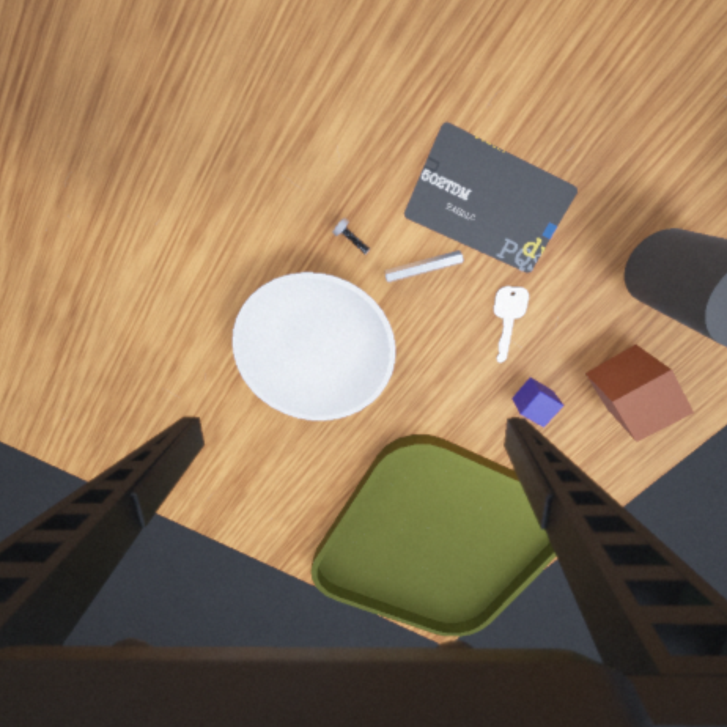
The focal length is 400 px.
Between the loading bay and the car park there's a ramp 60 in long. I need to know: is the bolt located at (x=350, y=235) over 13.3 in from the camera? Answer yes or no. no
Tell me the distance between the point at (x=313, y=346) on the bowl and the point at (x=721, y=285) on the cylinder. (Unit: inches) 8.5
